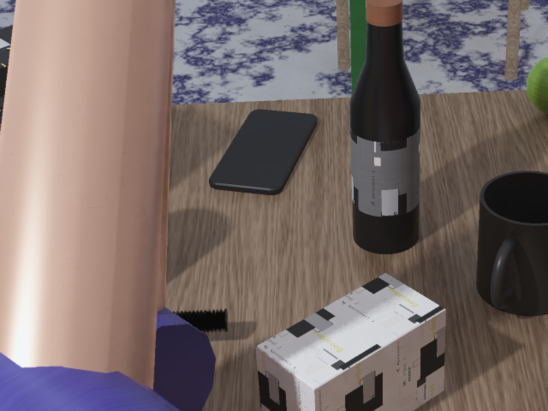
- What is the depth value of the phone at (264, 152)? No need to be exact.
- 124 cm
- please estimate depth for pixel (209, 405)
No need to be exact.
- 94 cm
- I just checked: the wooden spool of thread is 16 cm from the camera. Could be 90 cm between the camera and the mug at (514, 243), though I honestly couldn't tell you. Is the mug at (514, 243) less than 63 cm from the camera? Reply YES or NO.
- NO
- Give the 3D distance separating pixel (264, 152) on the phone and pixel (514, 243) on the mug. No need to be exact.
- 35 cm
